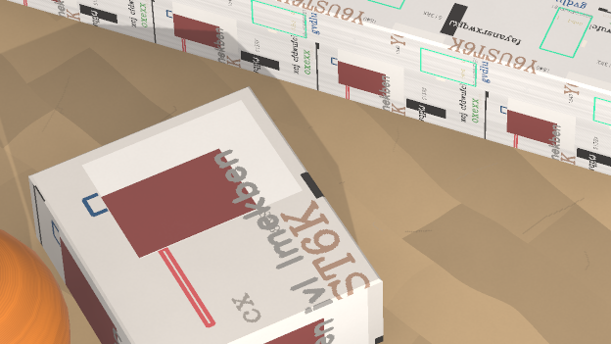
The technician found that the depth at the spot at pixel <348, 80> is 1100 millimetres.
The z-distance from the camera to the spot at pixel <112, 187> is 1048 millimetres.
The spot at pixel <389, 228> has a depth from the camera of 1074 millimetres.
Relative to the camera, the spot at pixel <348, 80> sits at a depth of 1100 millimetres.
